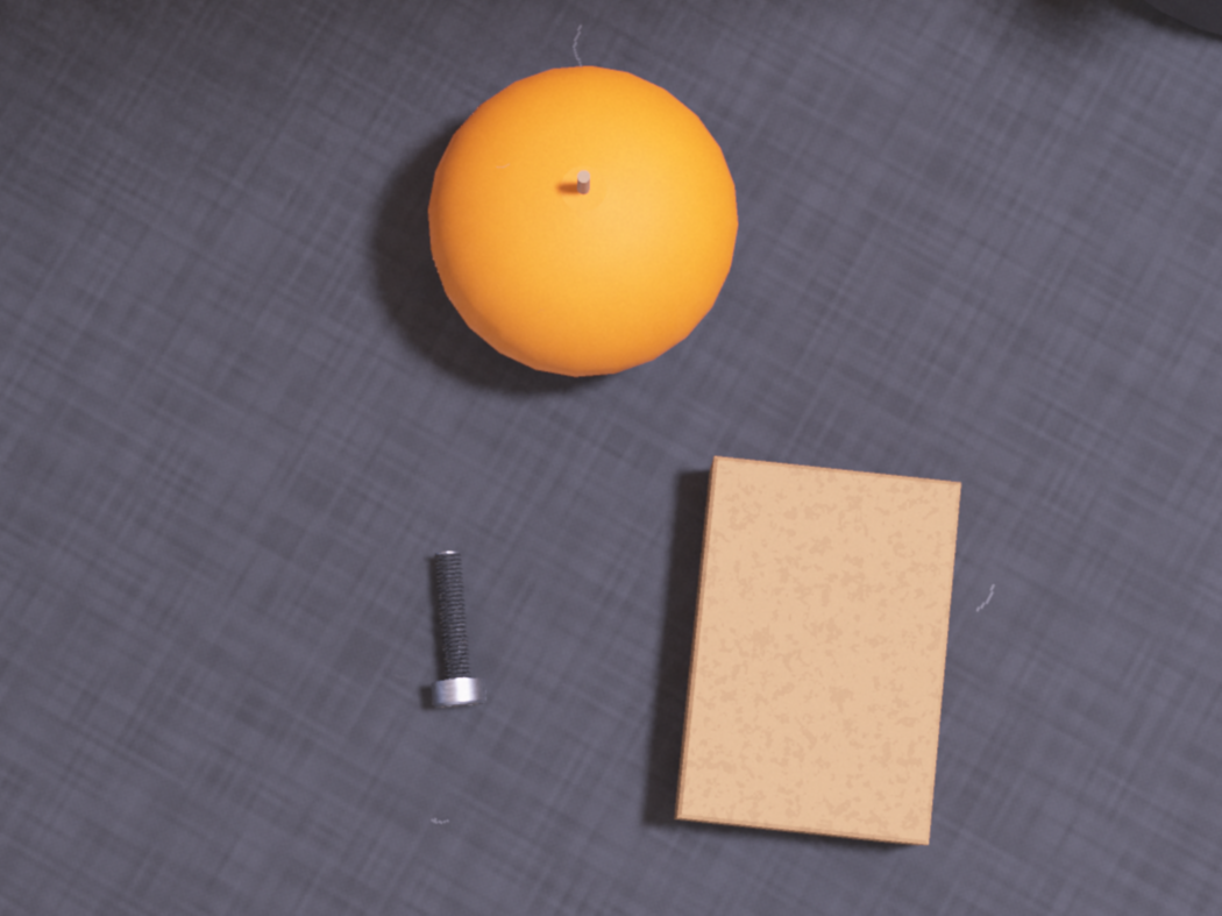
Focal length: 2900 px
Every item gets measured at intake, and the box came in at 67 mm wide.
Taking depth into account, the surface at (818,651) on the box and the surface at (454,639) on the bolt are 99 mm apart.
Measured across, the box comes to 67 mm.
